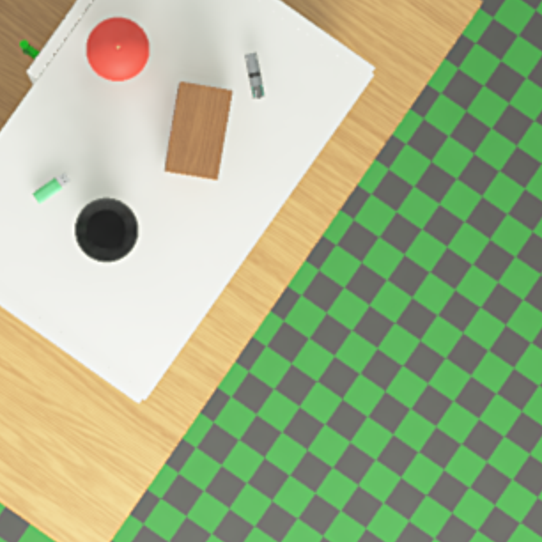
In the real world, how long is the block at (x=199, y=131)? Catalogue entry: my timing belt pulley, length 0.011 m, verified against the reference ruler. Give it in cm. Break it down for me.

Distance ≈ 245.2 cm
Endpoints: (190, 176), (205, 85)
Size in pixels = √((205 - 190)² + (176 - 85)²) = 92 px
Focal length ≈ 2270 px
Actual size = distance × size in pixels / focal length = 245.2 × 92 / 2270 = 9.9 cm
